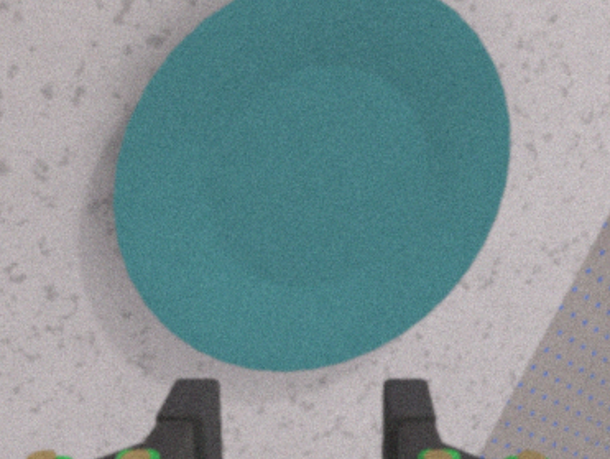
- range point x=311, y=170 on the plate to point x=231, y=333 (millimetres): 98
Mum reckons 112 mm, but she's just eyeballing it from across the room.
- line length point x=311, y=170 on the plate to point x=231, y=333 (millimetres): 98
